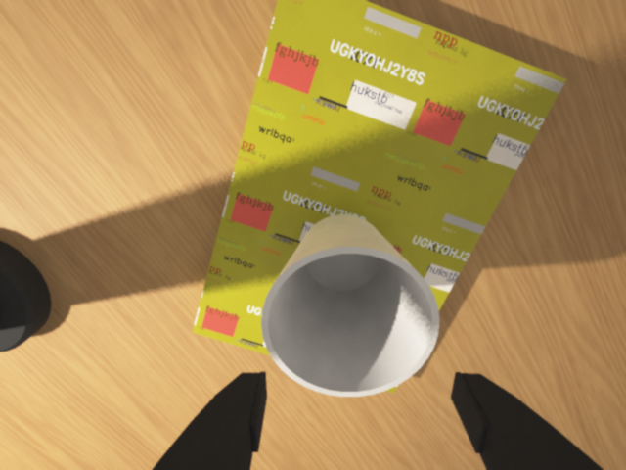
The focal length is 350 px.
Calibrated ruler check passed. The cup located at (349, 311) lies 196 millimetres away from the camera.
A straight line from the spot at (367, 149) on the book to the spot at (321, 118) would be 29 millimetres long.
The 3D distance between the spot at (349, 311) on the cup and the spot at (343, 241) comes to 72 millimetres.
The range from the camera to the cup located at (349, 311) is 196 millimetres.
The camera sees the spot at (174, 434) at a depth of 286 millimetres.
